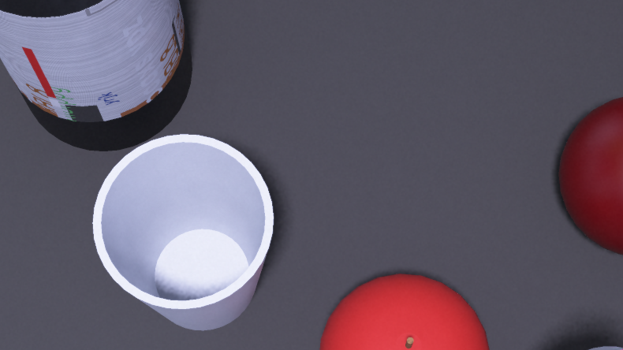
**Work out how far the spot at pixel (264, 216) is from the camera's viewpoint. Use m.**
0.536 meters

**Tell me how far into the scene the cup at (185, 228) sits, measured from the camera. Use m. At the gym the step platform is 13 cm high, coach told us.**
0.622 meters

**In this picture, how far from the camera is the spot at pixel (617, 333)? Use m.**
0.616 meters

